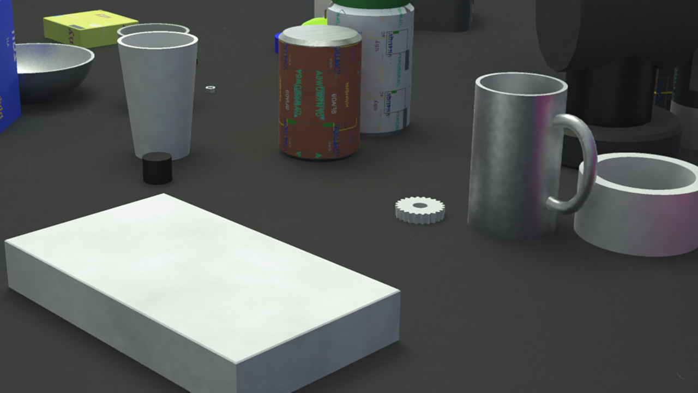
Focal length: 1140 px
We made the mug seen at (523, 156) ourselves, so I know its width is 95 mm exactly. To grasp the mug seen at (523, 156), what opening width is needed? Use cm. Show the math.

True span ~ 9.5 cm (from the question)
No estimate is needed, so the answer is 9.5 cm.
